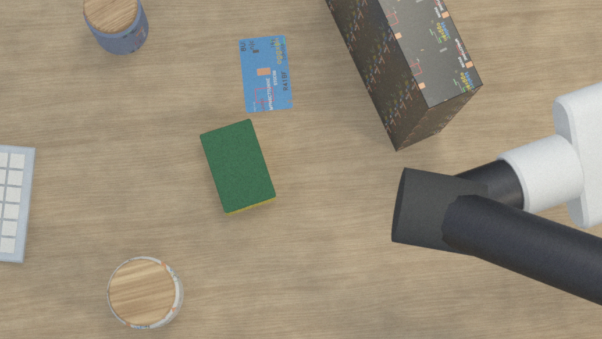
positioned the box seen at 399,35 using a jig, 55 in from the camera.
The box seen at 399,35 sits 55 in from the camera.
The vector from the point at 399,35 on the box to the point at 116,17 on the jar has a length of 16.3 in.
